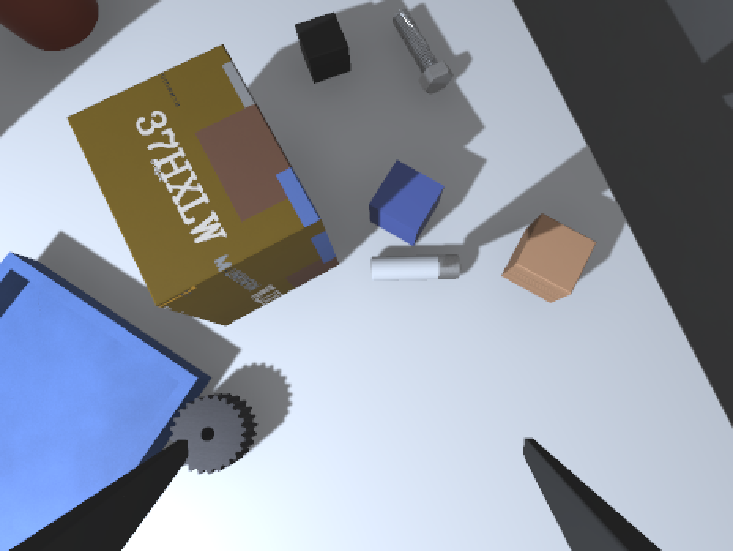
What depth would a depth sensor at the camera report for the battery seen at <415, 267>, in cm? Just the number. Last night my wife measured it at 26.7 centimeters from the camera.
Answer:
26.7
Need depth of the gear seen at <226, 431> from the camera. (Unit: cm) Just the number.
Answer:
24.4
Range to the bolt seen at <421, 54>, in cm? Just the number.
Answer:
29.3
